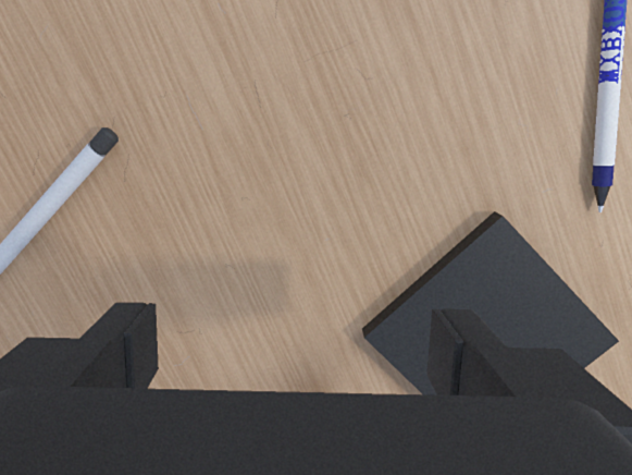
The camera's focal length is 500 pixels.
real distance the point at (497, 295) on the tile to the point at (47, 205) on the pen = 0.188 m
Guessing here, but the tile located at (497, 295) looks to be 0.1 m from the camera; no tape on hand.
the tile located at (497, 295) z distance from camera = 0.21 m
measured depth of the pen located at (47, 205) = 0.198 m
